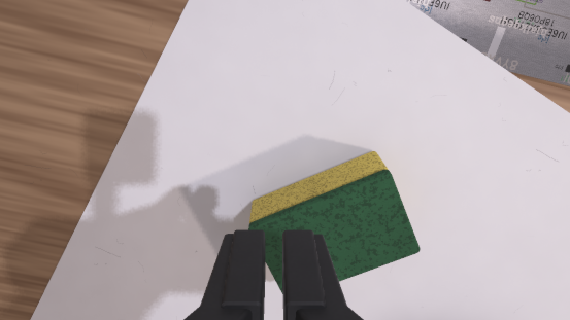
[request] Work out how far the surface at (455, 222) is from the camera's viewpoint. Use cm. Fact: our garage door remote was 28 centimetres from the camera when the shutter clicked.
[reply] About 27.8 centimetres from the camera.
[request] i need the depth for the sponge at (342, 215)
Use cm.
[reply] 23.3 centimetres.
